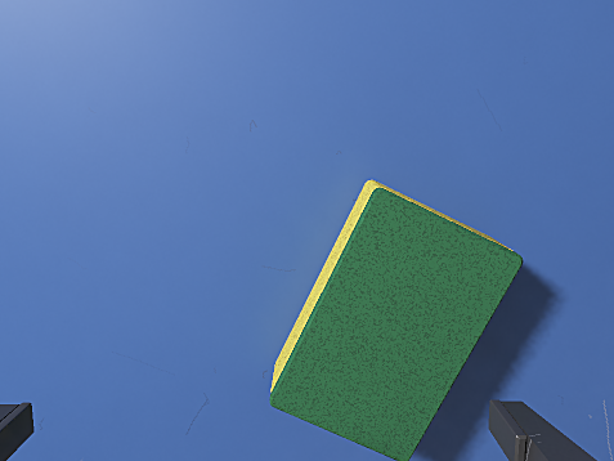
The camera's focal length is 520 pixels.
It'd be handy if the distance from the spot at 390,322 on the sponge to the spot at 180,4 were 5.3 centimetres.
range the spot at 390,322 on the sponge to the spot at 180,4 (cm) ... 15.6
